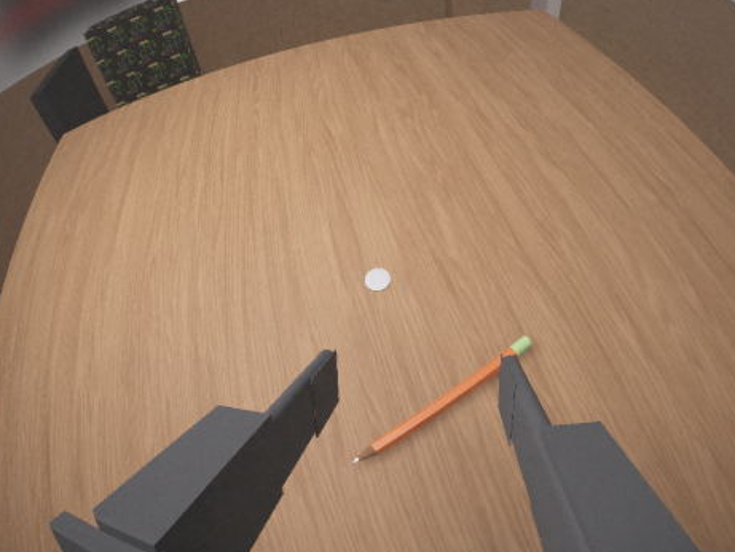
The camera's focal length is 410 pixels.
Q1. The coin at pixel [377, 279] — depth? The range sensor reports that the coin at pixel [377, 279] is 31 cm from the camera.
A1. 31 cm

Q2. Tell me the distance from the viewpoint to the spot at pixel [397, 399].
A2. 26.1 cm

